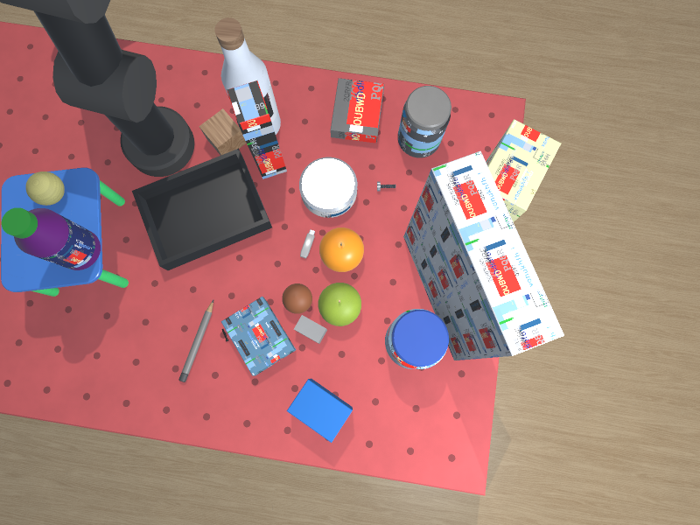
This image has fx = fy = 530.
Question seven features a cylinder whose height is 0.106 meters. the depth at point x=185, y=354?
0.751 meters
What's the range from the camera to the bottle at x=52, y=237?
0.578 meters
